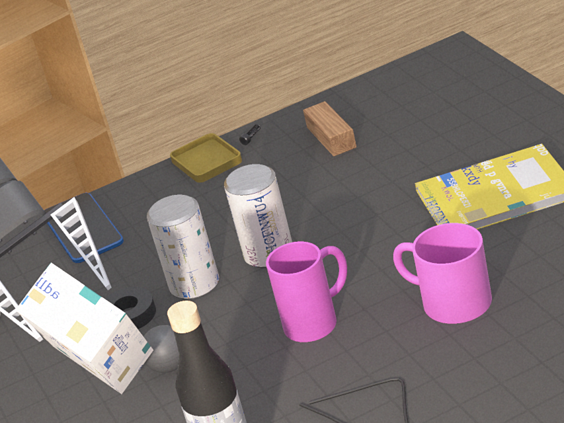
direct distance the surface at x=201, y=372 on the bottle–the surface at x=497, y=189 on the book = 0.59 m
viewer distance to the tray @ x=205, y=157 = 2.18 m
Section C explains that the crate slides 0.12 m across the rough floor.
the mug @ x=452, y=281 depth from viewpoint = 1.72 m
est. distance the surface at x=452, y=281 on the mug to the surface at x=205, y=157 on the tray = 0.57 m
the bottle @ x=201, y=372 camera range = 1.52 m
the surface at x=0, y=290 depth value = 1.62 m
